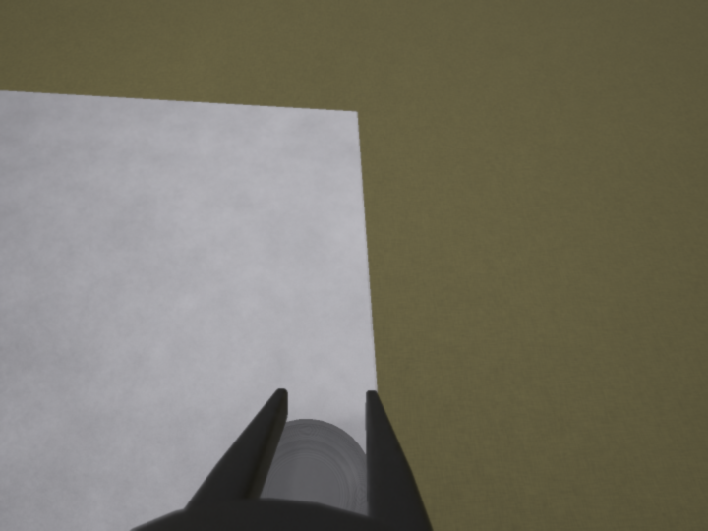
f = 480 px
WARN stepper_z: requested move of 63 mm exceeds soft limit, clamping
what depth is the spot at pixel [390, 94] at 1793 mm
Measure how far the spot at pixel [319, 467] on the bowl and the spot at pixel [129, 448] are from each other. 124 mm
